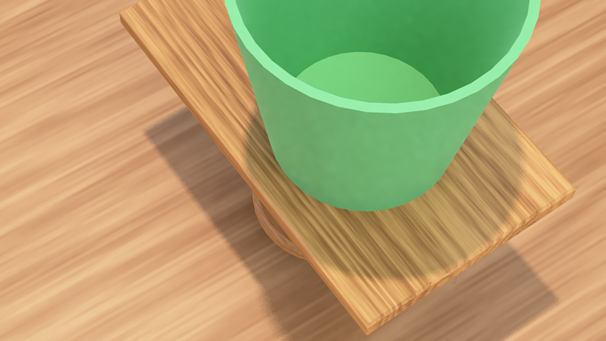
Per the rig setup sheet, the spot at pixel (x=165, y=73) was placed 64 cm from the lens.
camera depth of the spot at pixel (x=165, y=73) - 64 cm
